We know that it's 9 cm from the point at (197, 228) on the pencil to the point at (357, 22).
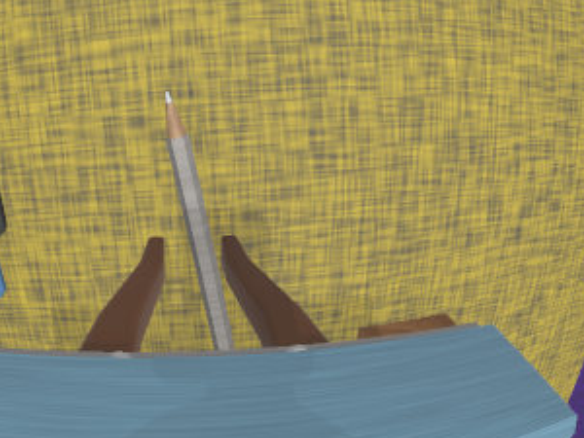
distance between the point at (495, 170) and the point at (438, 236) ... 4 cm.
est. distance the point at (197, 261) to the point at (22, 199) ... 7 cm.
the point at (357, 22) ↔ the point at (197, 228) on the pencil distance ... 9 cm.
